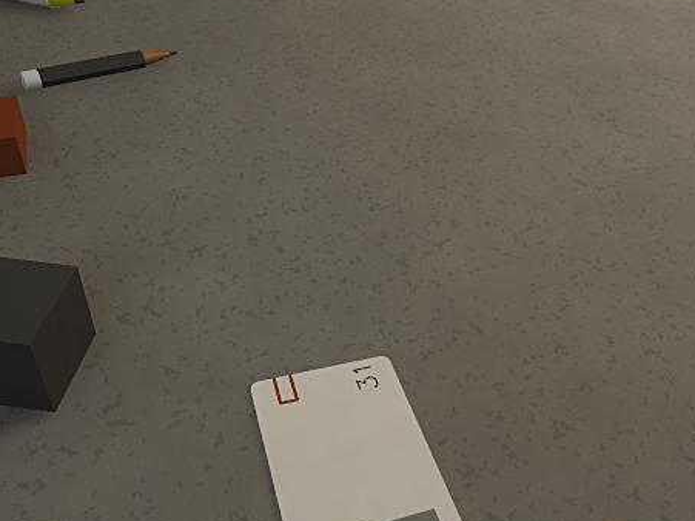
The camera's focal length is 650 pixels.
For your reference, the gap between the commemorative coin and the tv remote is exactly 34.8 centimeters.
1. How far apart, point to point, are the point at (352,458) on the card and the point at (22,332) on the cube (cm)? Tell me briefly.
About 11.3 cm apart.
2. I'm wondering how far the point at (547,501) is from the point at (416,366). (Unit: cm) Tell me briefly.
About 6.6 cm apart.
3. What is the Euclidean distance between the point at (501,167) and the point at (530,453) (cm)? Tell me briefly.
Close to 17.8 cm.
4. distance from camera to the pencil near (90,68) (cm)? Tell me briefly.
38.8 cm or so.
